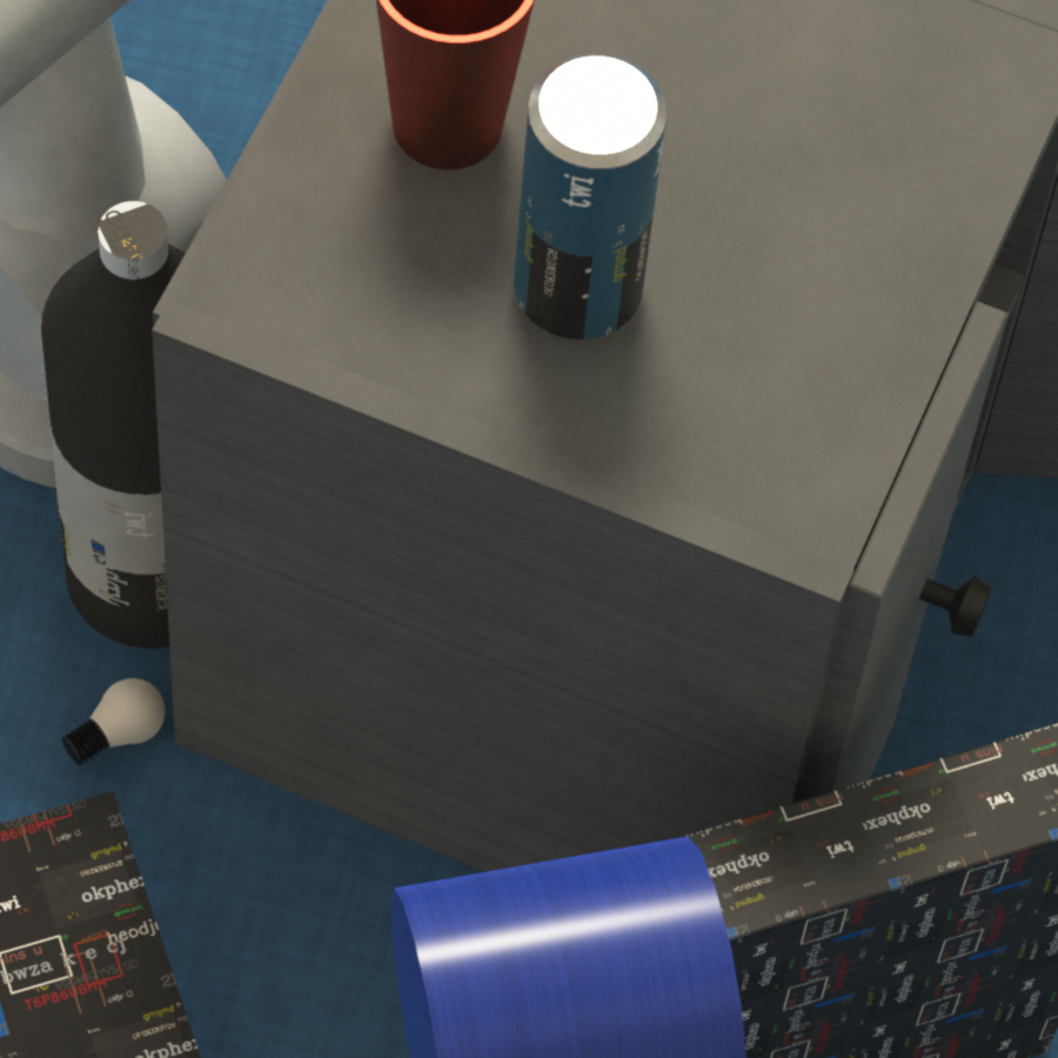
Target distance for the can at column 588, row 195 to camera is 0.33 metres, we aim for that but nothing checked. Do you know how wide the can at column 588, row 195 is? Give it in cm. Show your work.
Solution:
Depth ≈ 166.0 cm
Endpoints: (521, 191), (654, 203)
Apparent size = √((654 − 521)² + (203 − 191)²) = 134 px
Focal length ≈ 4250 px
Physical size = depth × apparent size ÷ focal length = 166.0 × 134 ÷ 4250 = 5.2 cm
